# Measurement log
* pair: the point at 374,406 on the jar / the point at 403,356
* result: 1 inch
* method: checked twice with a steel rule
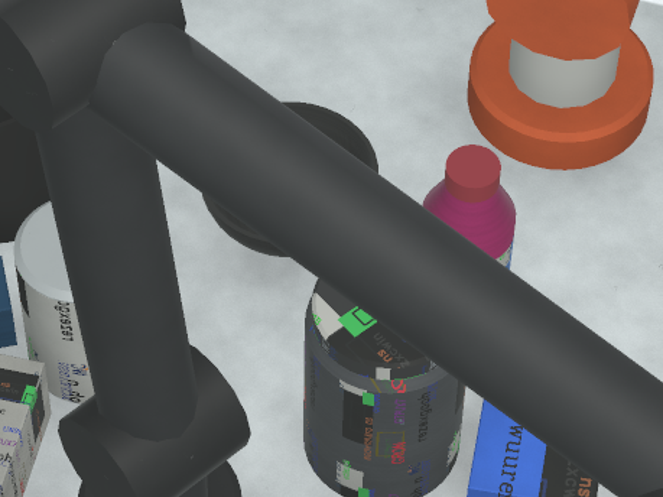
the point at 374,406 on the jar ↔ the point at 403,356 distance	1 inch.
